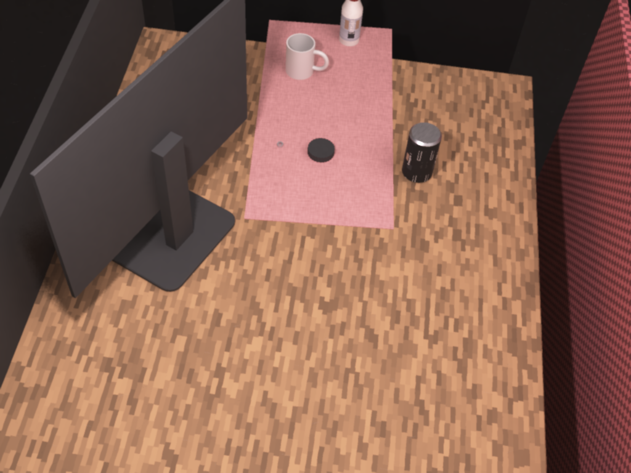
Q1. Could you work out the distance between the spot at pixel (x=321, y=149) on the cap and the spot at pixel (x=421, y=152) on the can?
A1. around 0.23 m

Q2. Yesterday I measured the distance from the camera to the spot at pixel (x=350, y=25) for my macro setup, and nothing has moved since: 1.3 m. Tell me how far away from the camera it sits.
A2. 1.3 m

